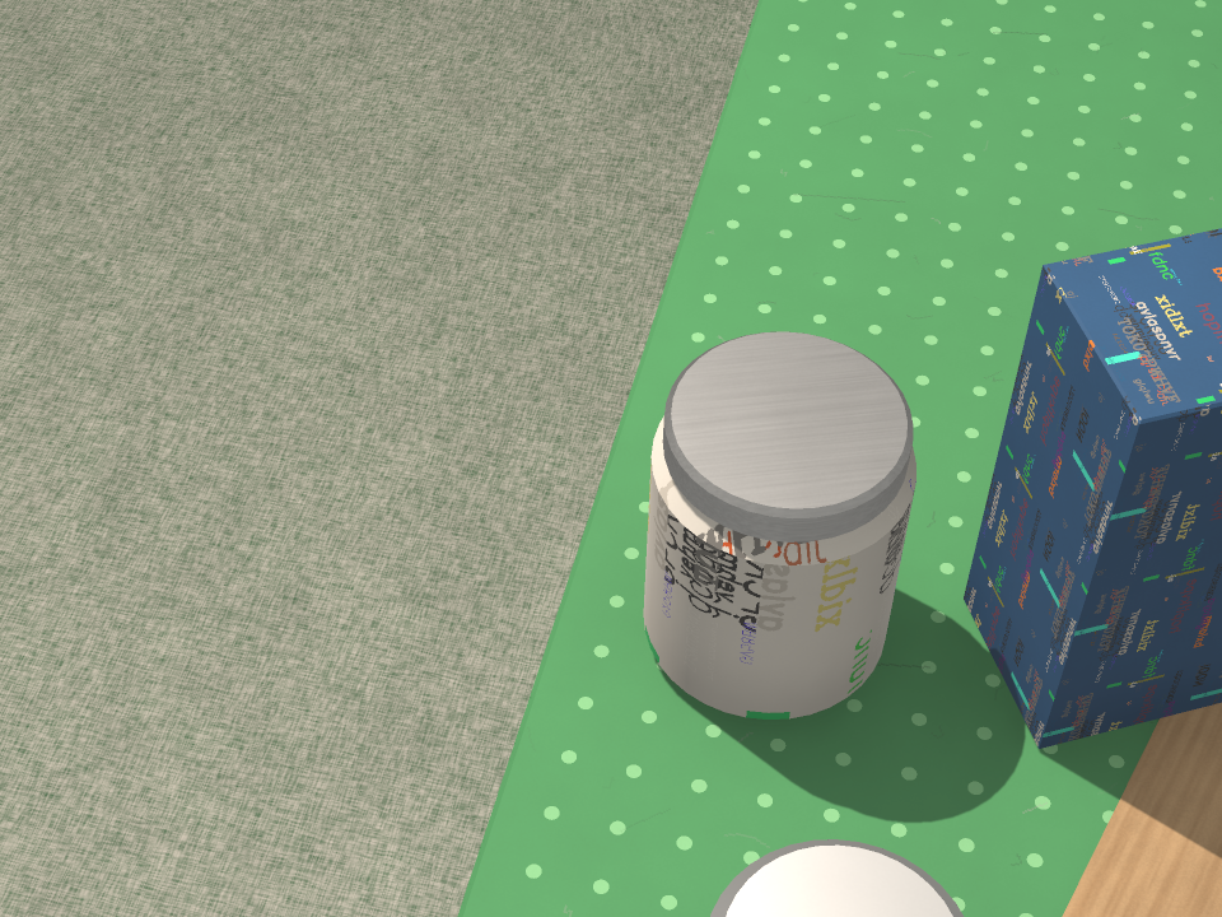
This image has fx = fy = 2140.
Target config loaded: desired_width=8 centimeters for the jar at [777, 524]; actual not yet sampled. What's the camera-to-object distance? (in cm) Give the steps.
Physical size ≈ 7.8 cm
Endpoints: (648, 519), (906, 532)
Size in pixels = √((906 - 648)² + (532 - 519)²) = 258 px
Depth = focal length × physical size / size in pixels = 2140 × 7.8 / 258 = 64.7 cm
